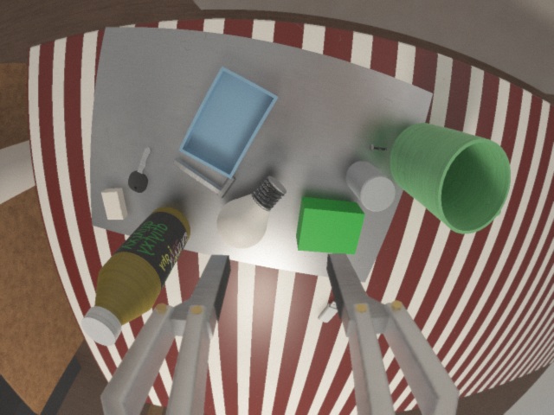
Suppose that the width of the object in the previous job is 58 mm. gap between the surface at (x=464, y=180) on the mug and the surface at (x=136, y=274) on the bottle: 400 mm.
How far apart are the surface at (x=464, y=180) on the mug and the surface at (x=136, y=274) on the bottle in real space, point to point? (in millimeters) 400 mm
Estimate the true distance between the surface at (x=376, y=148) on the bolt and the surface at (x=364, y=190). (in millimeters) approximately 82 mm
